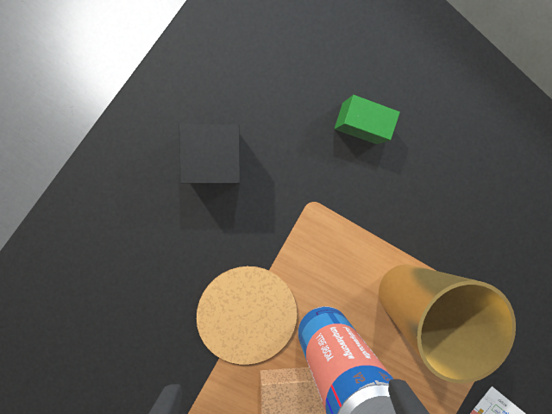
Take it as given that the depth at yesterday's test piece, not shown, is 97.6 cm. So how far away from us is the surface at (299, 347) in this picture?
32.6 cm.
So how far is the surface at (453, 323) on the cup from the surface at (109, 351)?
32.6 cm.
